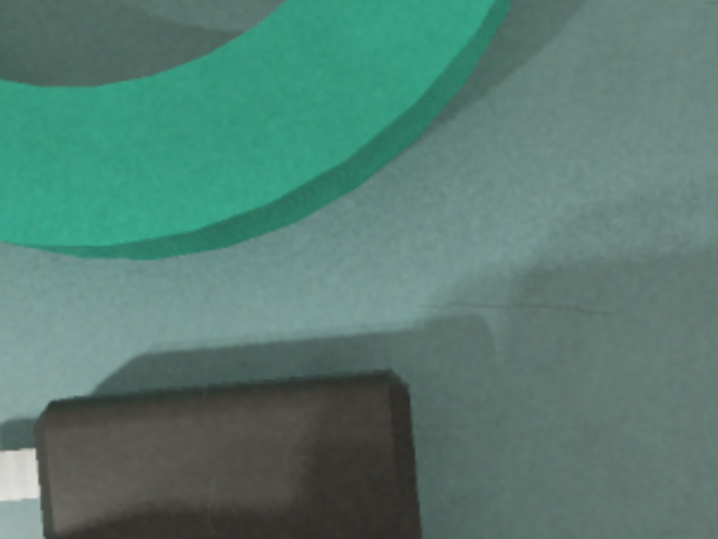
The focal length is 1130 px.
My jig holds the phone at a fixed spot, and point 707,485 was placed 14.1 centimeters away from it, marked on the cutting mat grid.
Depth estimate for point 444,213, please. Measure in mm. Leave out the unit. 145
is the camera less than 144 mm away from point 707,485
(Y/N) Y
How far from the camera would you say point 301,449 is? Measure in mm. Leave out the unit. 127
